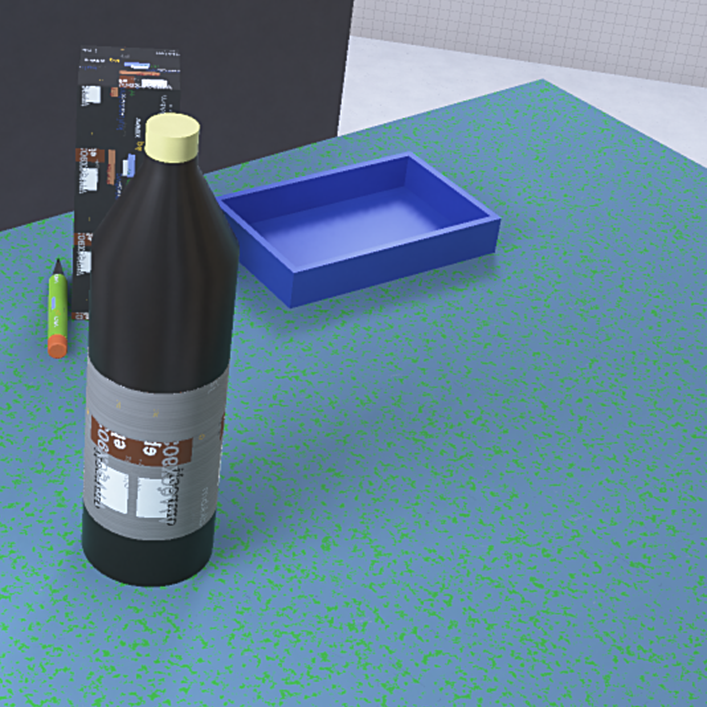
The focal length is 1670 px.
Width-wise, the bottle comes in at 8.5 centimeters.
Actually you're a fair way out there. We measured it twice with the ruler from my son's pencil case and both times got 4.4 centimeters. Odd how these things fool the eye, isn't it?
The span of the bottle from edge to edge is 4.4 centimeters.
